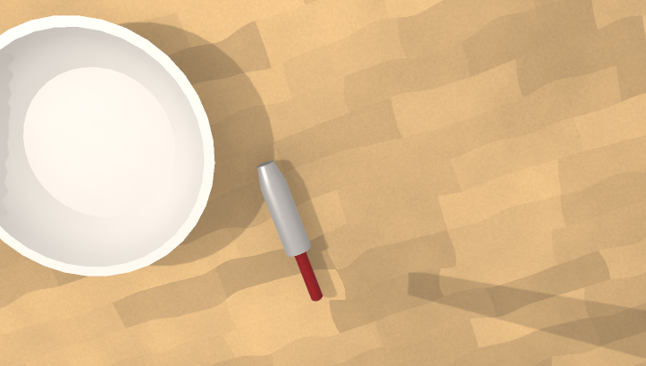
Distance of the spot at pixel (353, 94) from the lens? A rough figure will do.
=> 18 centimetres
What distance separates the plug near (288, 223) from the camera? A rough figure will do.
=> 19 centimetres
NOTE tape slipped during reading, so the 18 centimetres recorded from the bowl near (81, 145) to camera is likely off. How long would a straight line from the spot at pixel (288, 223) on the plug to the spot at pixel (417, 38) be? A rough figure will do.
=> 7 centimetres
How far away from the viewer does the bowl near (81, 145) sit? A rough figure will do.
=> 19 centimetres
